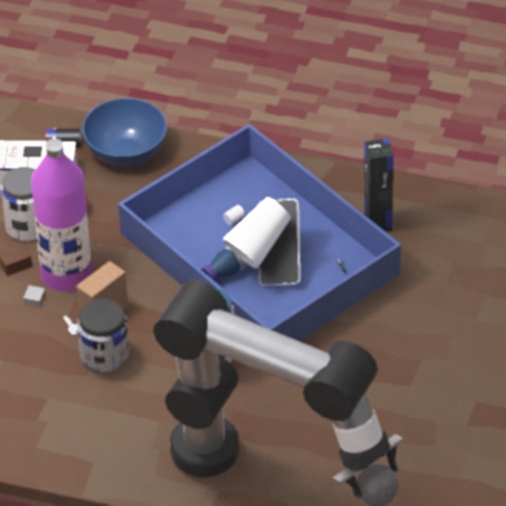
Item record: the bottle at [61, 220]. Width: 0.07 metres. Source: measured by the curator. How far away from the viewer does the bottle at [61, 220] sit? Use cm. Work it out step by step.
Real span = 7.0 cm (as stated)
Opposite edges: (35, 218), (86, 212)
Apparent span = sqrt((86 - 35)^2 + (218 - 212)^2) = 51 px
Focal length: about 3030 px
Depth = focal length * real span / apparent span = 3030 * 7.0 / 51 = 415.9 cm
